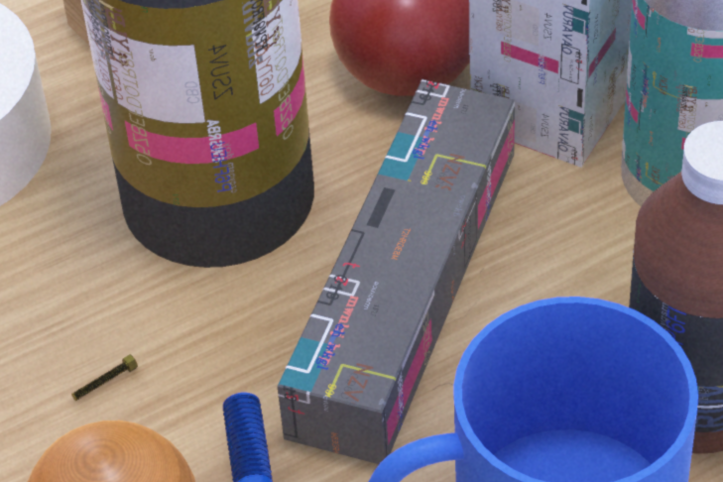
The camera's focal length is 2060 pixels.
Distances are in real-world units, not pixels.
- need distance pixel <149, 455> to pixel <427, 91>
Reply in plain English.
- Pixel <149, 455> and pixel <427, 91> are 239 mm apart.
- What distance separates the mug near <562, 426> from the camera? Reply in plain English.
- The camera is separated from the mug near <562, 426> by 842 mm.
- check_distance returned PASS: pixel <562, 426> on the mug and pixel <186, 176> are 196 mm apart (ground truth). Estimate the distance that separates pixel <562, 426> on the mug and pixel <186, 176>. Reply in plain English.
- The distance from pixel <562, 426> on the mug to pixel <186, 176> is 196 mm.
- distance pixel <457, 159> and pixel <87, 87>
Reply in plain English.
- A straight line from pixel <457, 159> to pixel <87, 87> would be 208 mm long.
